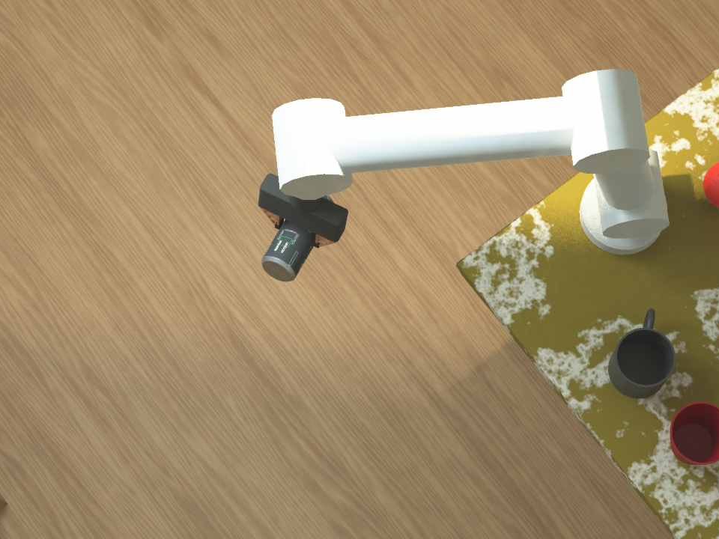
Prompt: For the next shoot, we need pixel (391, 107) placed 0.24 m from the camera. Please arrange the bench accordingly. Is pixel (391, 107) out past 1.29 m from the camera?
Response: Yes.

